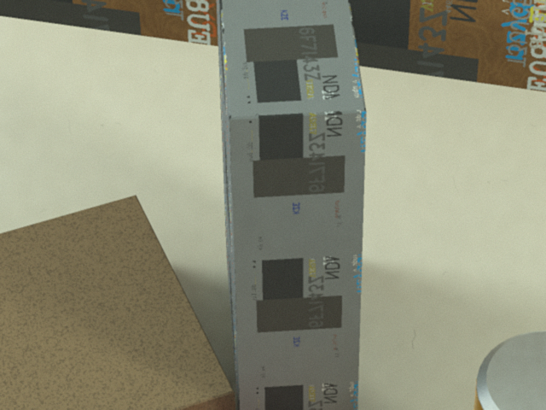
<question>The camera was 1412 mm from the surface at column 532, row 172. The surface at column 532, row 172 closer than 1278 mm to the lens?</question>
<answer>No</answer>
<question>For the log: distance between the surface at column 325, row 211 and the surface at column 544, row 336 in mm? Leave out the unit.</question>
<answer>143</answer>
